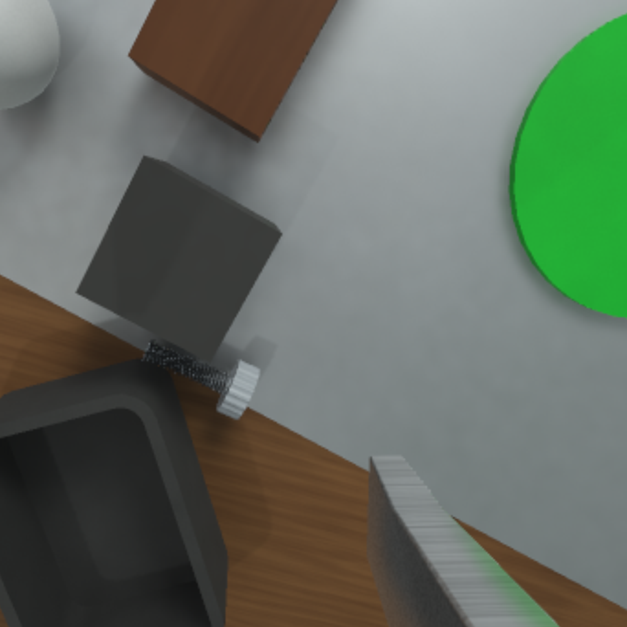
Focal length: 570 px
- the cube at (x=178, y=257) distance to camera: 152 millimetres
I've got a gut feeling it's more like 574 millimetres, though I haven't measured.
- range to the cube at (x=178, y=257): 152 millimetres
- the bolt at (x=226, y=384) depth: 192 millimetres
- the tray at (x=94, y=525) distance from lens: 208 millimetres
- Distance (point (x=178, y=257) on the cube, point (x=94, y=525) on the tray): 120 millimetres
